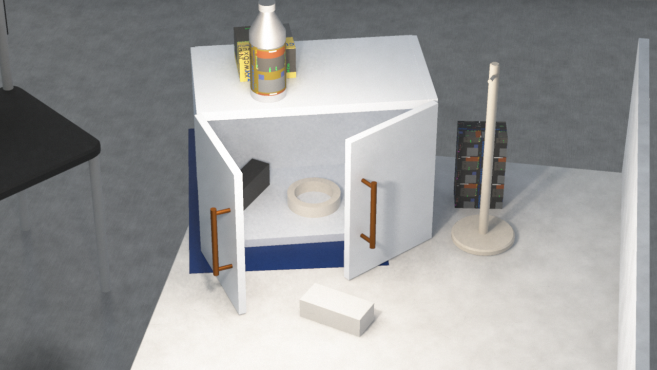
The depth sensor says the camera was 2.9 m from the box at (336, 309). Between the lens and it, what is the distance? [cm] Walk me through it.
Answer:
Depth: about 290.0 cm (your figure)
No estimate is needed, so the answer is 290.0 cm.
